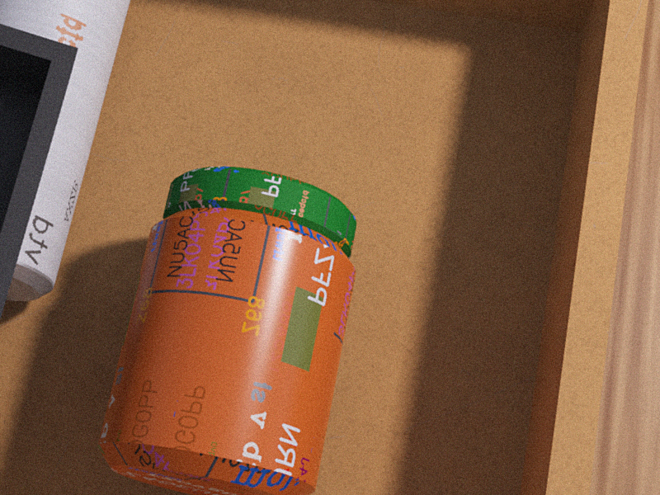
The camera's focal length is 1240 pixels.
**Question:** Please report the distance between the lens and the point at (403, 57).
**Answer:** About 50.1 centimeters.

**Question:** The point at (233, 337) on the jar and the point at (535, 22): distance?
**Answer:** About 19.9 centimeters.

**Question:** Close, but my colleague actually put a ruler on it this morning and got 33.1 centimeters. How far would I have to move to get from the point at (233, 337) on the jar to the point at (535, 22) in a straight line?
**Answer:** 33.1 centimeters.

